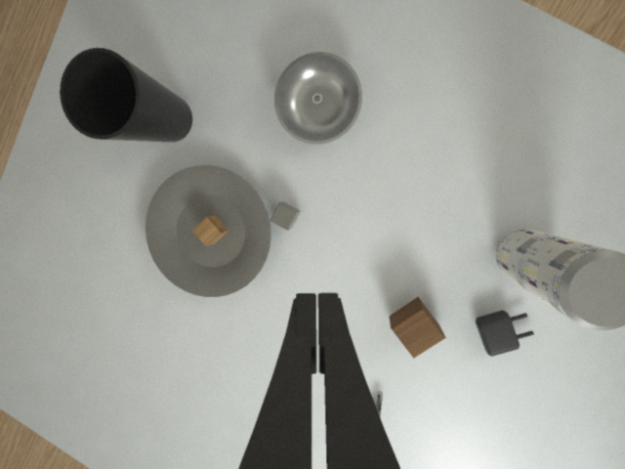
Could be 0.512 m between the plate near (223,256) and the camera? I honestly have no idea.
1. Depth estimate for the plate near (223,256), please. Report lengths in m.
Approximately 0.415 m.
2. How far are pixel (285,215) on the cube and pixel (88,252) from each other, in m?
Approximately 0.25 m.
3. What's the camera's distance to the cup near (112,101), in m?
Approximately 0.354 m.
